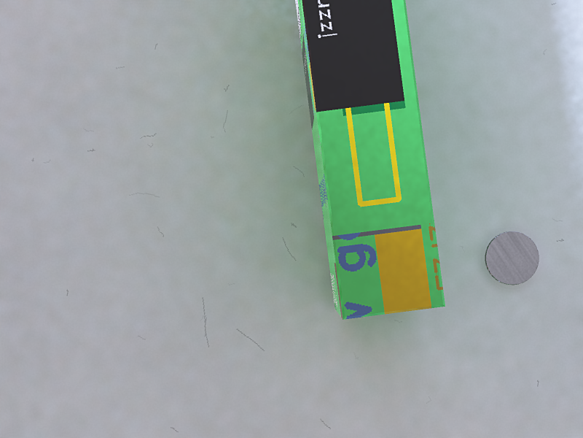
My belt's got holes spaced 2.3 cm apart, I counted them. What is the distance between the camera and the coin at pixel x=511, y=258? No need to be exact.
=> Somewhere near 52 cm.
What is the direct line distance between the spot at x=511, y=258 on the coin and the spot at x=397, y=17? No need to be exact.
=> Roughly 13 cm in a straight line.
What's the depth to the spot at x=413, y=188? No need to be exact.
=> About 44 cm from the camera.
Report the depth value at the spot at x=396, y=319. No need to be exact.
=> It's roughly 52 cm from the lens.
